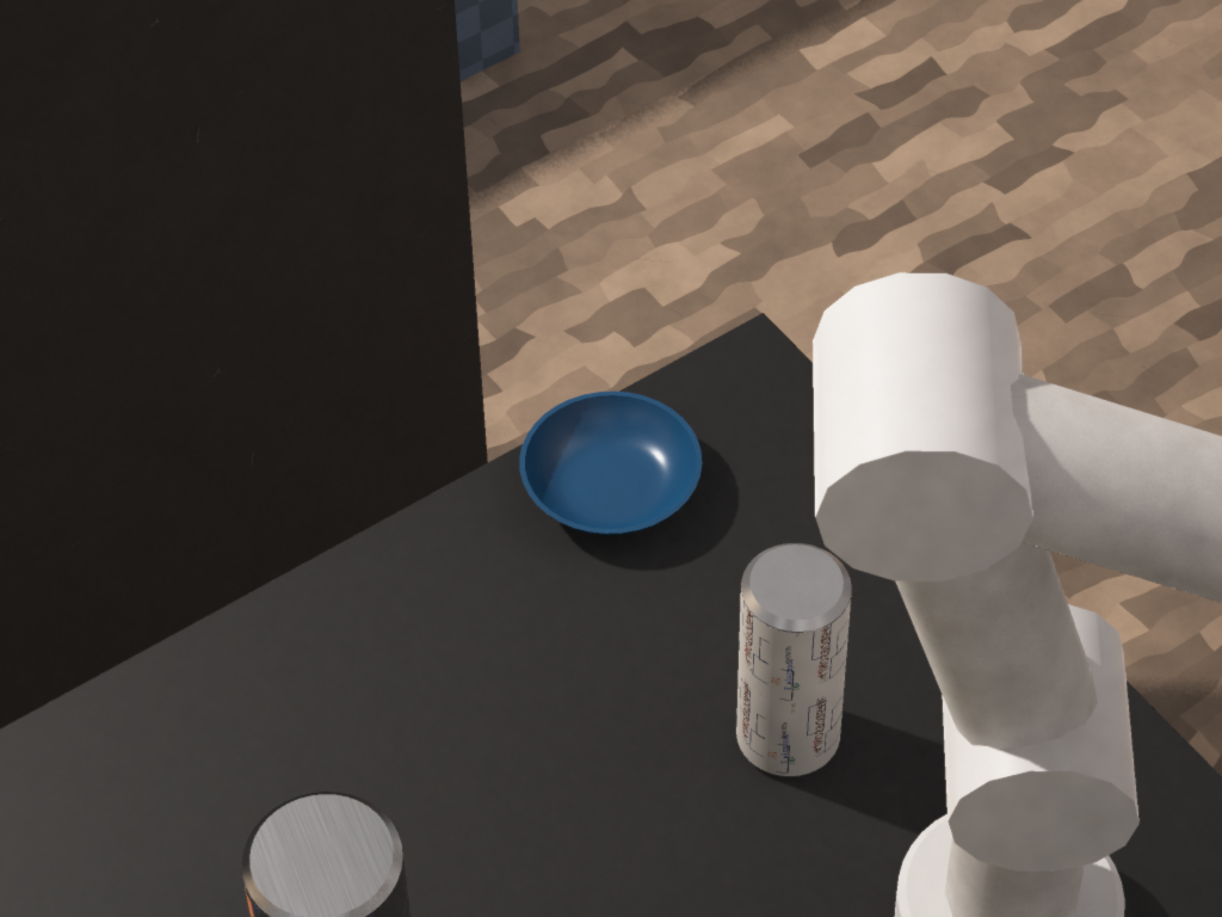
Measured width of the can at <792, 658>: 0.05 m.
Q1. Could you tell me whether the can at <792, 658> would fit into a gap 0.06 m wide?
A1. yes

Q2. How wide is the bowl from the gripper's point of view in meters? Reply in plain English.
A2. 0.1 m

